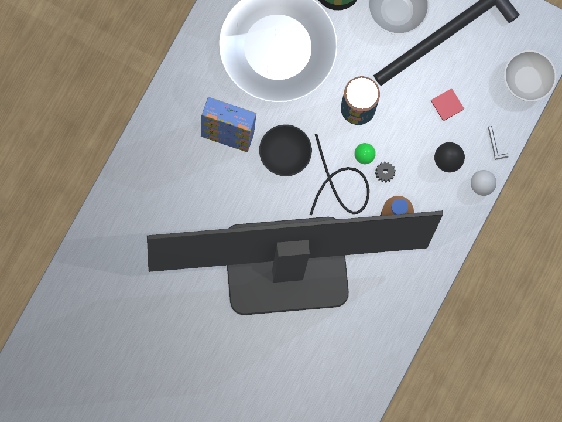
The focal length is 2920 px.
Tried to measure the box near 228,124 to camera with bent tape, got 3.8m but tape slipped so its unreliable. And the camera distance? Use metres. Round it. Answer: approximately 5.3m
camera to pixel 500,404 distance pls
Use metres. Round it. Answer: approximately 6.1m
